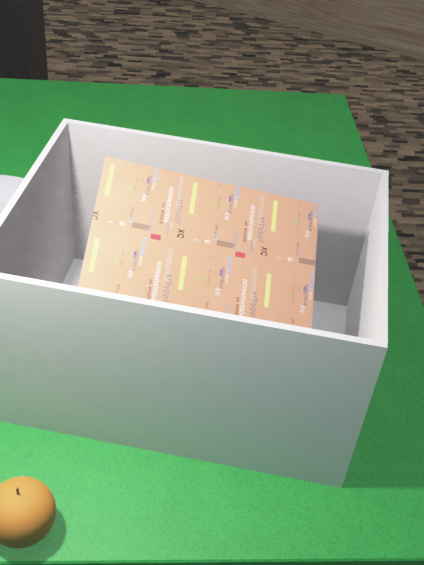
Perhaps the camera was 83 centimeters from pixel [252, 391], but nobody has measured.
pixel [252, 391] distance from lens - 76 centimeters
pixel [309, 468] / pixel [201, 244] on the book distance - 27 centimeters
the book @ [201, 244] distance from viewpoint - 81 centimeters
